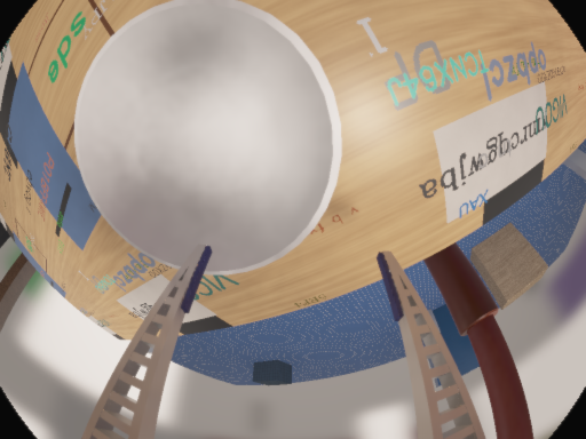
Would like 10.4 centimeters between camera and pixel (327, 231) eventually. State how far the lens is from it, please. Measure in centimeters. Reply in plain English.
Somewhere near 12.8 cm.

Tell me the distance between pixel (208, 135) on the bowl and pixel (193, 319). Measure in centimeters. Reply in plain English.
Looks like 20.6 cm.

